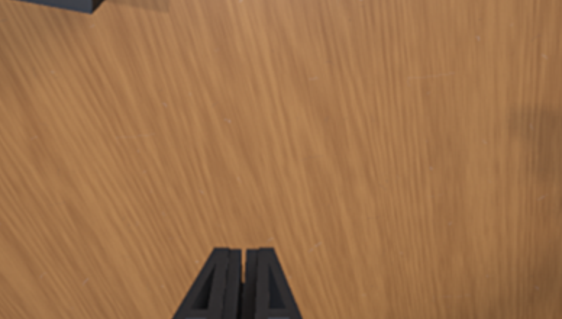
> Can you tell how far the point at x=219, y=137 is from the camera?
The camera is 33.6 cm from the point at x=219, y=137.
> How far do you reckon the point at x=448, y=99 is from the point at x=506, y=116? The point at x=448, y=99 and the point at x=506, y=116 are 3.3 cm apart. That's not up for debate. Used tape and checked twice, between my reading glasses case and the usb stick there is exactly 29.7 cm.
It comes to 3.3 cm.
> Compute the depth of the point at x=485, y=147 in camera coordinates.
The depth is 31.1 cm.
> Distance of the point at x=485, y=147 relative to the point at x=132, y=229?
I get 21.7 cm.
